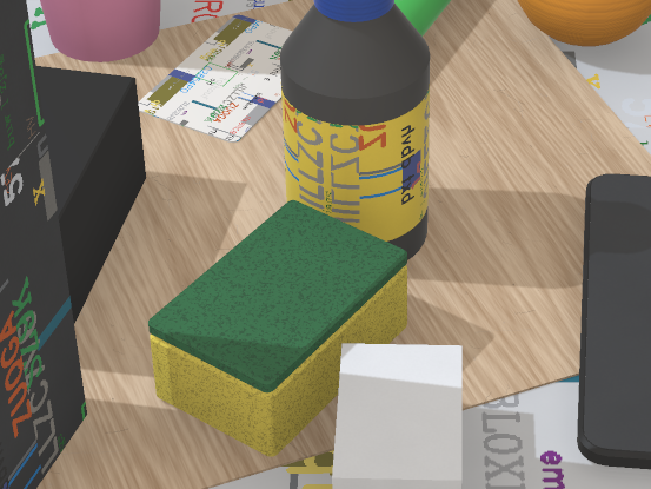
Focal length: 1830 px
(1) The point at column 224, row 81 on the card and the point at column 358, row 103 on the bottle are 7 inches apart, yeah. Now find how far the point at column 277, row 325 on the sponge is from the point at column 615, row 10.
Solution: I get 11 inches.
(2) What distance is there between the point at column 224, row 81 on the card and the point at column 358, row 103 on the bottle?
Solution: Straight line: 7 inches.
